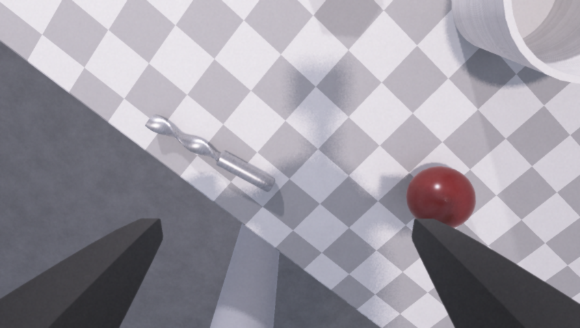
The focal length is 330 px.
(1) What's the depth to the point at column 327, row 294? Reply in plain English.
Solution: Depth: 123.2 cm.
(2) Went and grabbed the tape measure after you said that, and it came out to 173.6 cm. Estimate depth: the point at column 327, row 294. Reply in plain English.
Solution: It's 173.6 cm, as stated.
